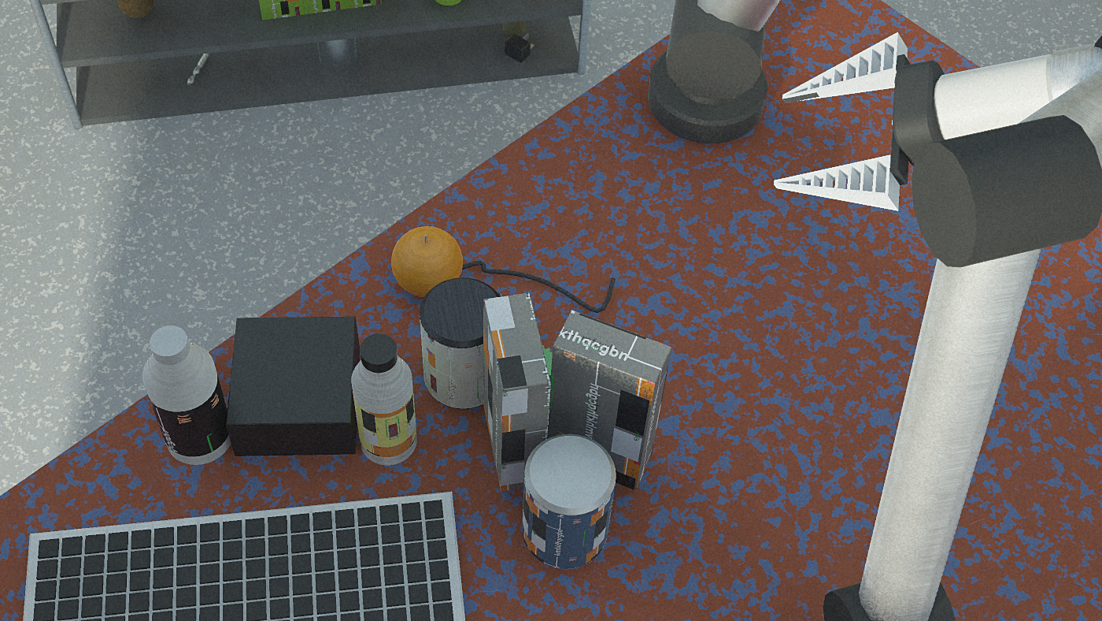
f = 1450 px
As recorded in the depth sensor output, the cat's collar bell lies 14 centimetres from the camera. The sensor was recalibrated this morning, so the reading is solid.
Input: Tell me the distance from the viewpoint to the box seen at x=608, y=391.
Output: 117 centimetres
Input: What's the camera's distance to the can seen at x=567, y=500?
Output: 115.1 centimetres
